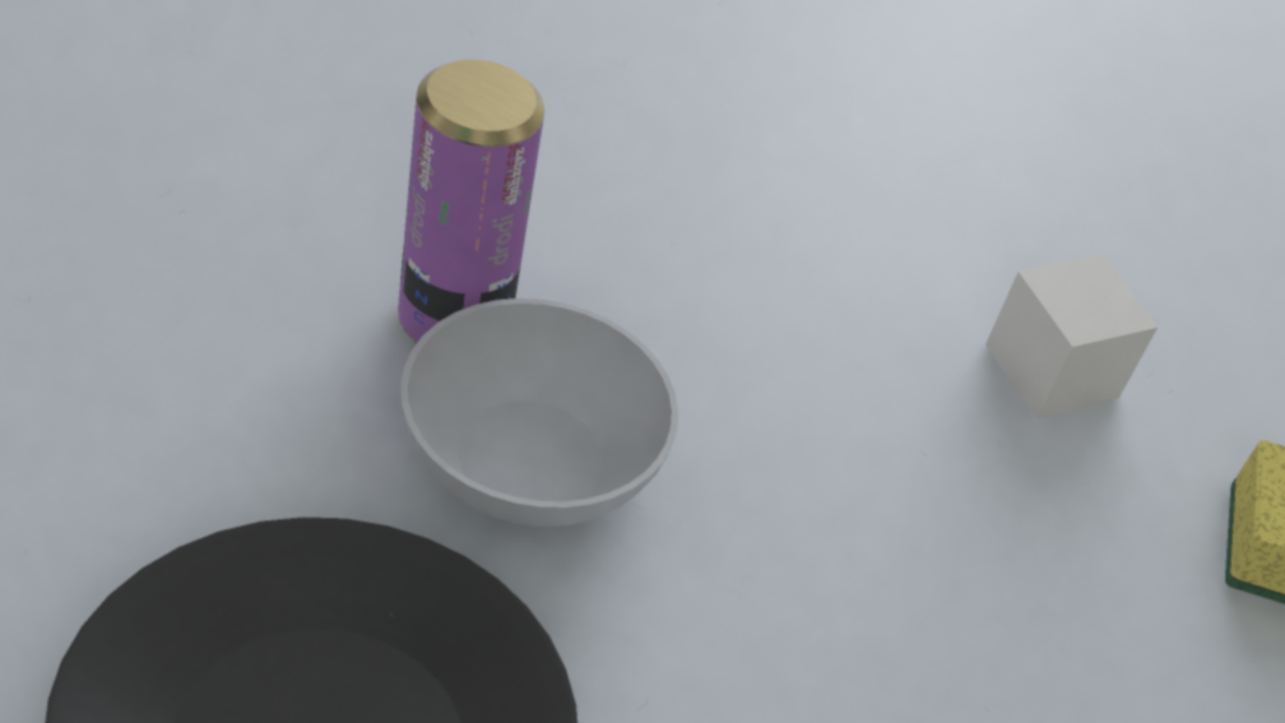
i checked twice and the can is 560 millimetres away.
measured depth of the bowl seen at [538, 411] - 611 millimetres
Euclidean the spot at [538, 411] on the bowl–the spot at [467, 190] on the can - 83 millimetres
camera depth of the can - 560 millimetres
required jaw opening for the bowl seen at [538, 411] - 87 millimetres
